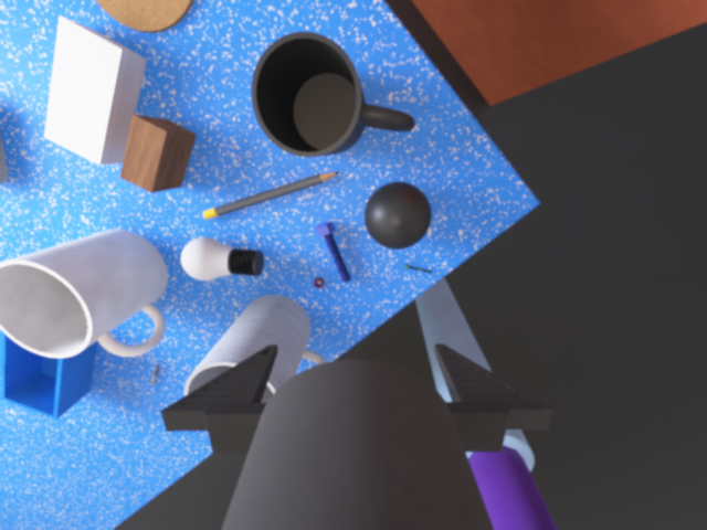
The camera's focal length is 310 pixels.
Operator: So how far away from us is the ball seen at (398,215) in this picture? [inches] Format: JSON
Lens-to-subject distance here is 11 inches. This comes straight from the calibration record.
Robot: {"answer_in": 11}
